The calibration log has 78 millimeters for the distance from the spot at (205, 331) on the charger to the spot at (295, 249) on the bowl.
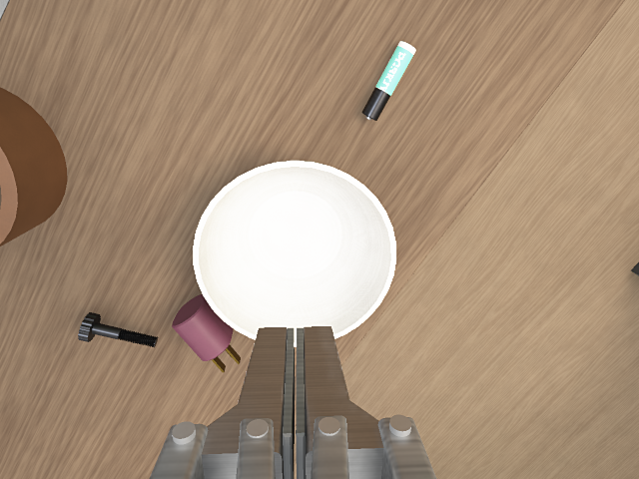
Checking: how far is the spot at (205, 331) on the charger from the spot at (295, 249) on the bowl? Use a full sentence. The vector from the spot at (205, 331) on the charger to the spot at (295, 249) on the bowl has a length of 78 millimeters.
